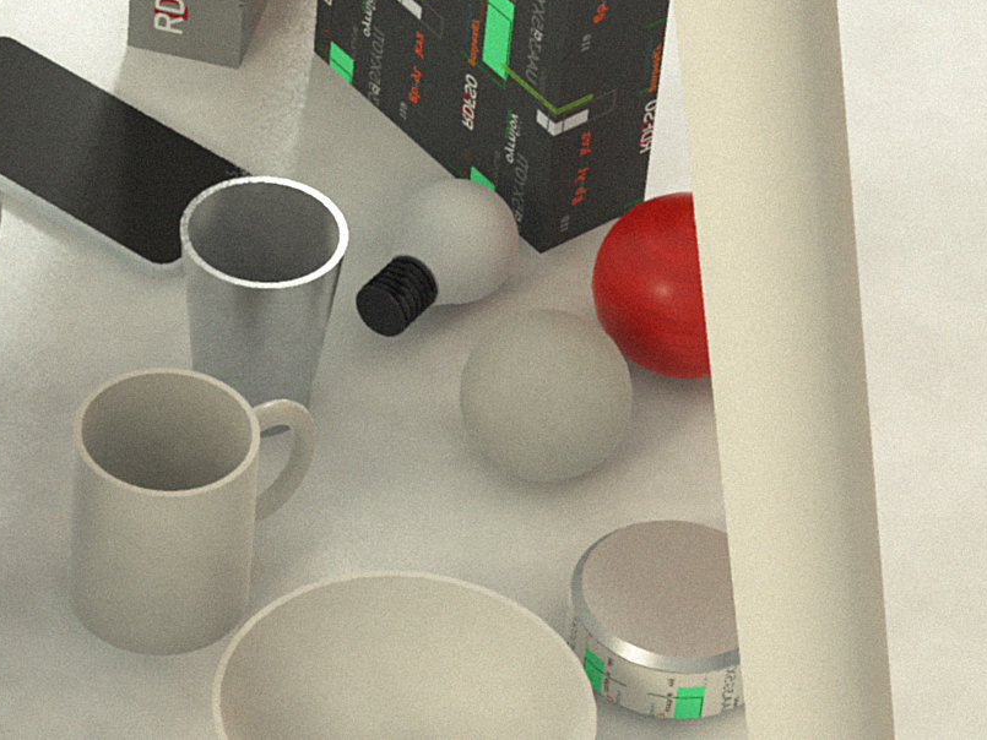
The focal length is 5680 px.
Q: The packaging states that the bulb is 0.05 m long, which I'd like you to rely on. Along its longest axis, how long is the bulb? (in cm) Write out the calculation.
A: Real size = 5.0 cm (your figure)
So the length is 5.0 cm.
